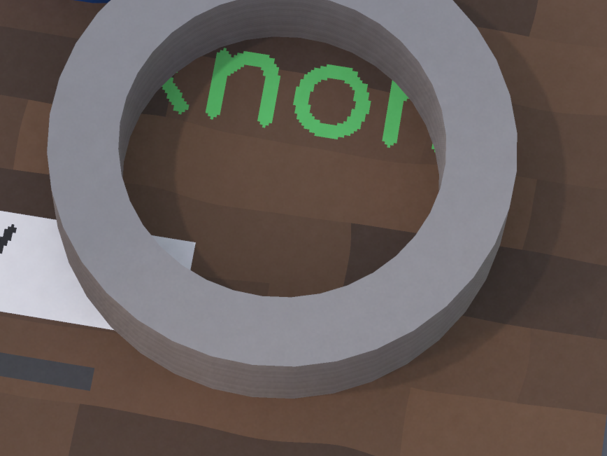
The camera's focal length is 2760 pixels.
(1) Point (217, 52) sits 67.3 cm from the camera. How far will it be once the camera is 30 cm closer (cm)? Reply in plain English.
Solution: It works out to 37.3 cm.
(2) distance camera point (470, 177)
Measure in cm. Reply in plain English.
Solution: The scene depth at point (470, 177) is 63.7 cm.
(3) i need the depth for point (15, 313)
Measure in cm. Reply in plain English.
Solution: The z-distance from the camera to point (15, 313) is 64.8 cm.
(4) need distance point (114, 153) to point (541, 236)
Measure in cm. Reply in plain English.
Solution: Taking depth into account, point (114, 153) and point (541, 236) are 10.4 cm apart.
